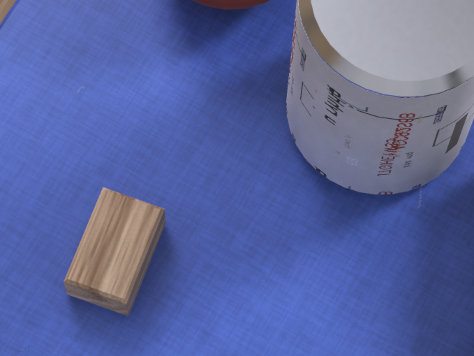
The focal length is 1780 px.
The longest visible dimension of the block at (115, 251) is 4.2 centimetres.
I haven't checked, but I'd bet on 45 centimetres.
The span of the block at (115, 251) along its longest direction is 4.2 centimetres.
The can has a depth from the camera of 60.4 centimetres.
